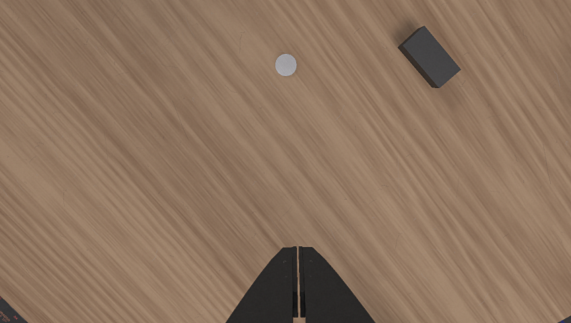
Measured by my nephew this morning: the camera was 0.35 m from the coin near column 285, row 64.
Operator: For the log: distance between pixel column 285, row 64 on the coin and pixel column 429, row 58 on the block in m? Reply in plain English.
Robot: Straight-line distance, pixel column 285, row 64 on the coin to pixel column 429, row 58 on the block: 0.136 m.
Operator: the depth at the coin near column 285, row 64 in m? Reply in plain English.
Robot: The coin near column 285, row 64 is at a depth of 0.35 m.
